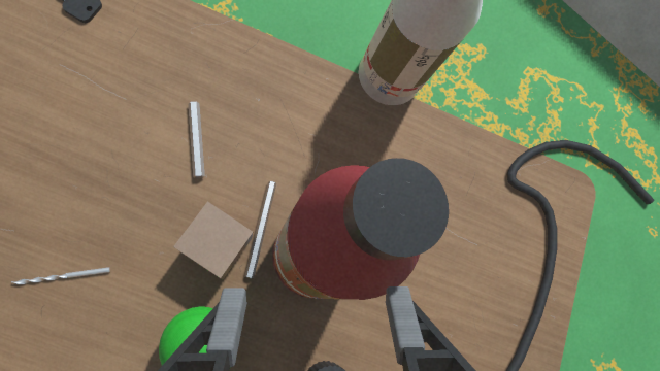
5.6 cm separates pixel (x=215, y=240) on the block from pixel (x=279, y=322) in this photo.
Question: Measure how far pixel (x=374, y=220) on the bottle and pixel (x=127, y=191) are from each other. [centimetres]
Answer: 17 cm

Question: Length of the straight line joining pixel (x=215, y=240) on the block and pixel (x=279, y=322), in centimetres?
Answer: 5.6 cm

